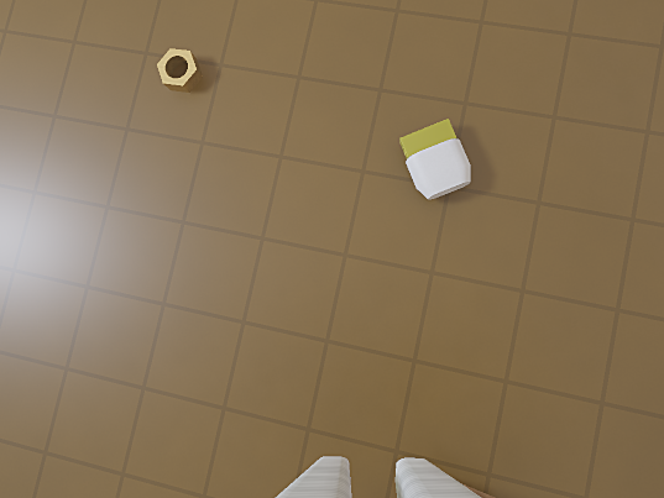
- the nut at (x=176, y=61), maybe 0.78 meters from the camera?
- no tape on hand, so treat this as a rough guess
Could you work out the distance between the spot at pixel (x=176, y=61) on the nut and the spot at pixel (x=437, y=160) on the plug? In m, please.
0.124

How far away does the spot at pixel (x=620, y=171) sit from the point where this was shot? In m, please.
0.237

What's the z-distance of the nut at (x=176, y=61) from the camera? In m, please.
0.262

